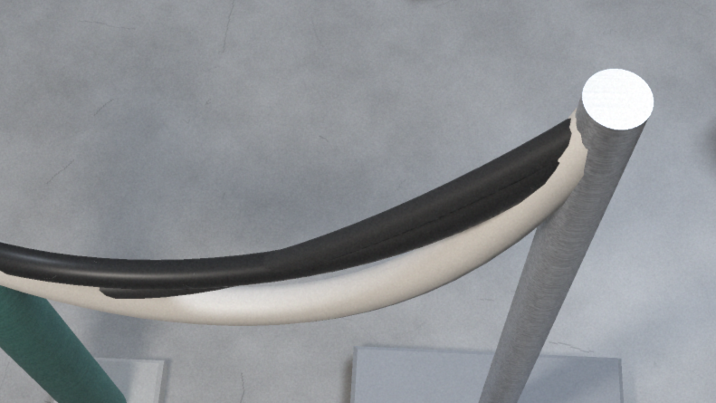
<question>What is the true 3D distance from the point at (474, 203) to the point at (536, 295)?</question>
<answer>57 millimeters</answer>
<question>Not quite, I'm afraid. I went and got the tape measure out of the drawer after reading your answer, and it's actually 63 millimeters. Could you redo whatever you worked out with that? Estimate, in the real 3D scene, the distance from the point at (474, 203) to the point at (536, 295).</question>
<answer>63 millimeters</answer>
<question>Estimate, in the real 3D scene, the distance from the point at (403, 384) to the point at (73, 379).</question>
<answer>172 millimeters</answer>
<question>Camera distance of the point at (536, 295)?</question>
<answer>344 millimeters</answer>
